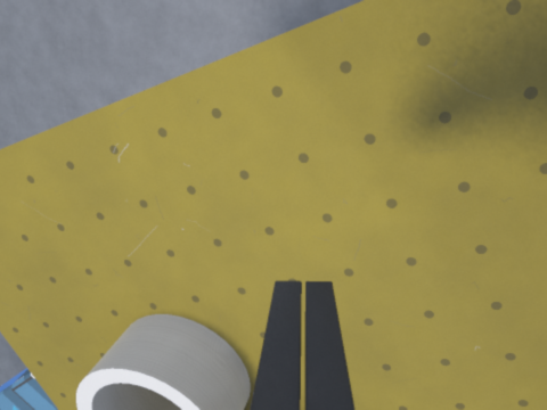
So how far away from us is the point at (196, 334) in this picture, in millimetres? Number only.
297

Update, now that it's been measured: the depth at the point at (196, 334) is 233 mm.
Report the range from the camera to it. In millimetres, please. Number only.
233

